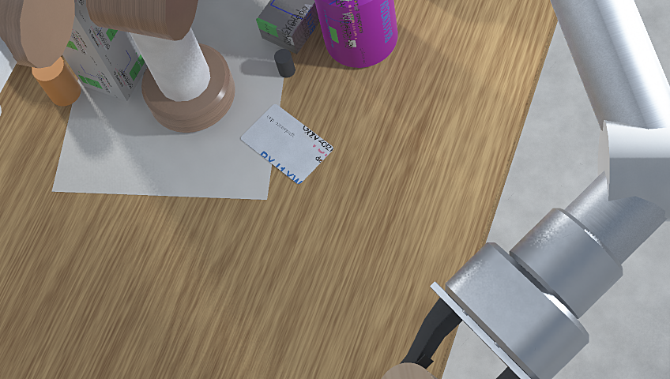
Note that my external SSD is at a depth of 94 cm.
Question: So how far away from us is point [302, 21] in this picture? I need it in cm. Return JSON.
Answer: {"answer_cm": 108.8}

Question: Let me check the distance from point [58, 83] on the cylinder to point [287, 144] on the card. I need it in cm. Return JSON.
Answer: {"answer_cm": 25}

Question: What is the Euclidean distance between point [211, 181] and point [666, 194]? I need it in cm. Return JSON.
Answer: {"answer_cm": 50}

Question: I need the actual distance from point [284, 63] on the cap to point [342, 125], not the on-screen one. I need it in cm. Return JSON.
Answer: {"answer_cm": 8.9}

